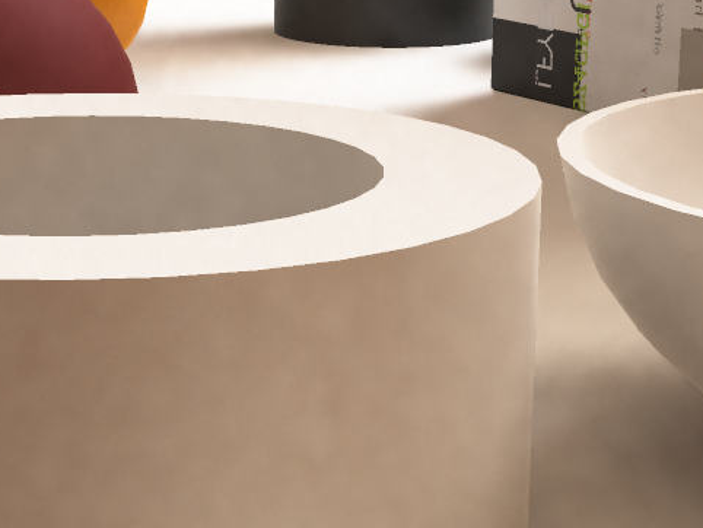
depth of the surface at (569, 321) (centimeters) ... 39.3
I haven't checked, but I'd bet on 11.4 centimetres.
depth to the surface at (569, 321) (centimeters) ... 39.3
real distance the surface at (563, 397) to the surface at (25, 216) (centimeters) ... 9.1
